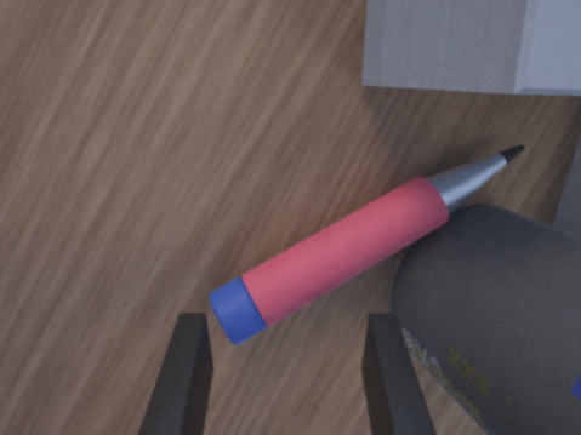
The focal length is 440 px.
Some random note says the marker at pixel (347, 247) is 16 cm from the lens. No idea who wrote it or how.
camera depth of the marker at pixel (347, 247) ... 13.4 cm
